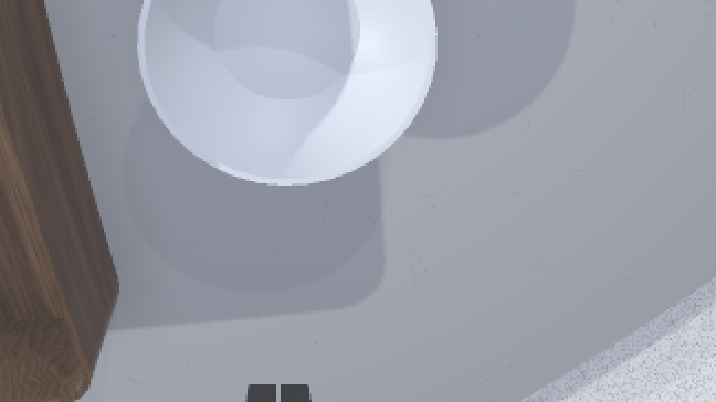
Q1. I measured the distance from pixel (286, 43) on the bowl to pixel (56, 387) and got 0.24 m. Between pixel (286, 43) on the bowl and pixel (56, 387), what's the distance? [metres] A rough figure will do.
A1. 0.24 m

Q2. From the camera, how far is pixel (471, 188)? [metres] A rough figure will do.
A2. 0.42 m

